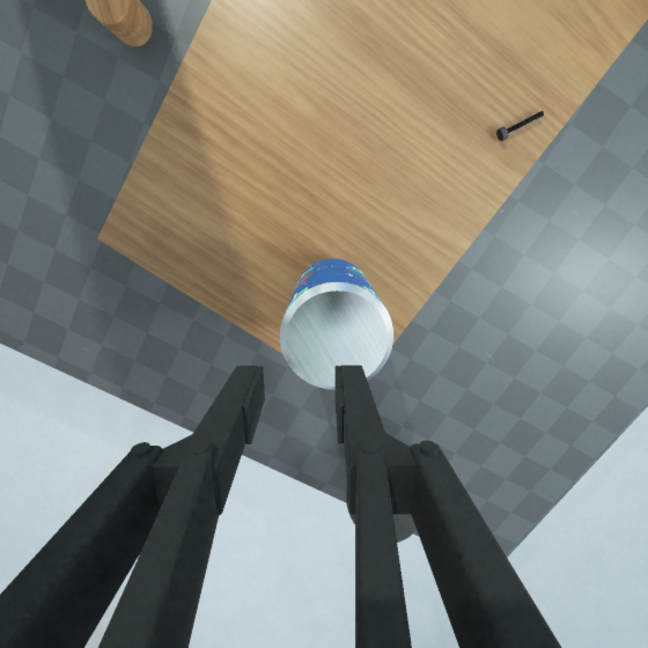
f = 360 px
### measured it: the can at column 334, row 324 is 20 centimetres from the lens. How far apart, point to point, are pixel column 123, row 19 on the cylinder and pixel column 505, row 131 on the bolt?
27.7 centimetres

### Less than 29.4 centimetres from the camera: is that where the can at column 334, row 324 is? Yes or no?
Yes

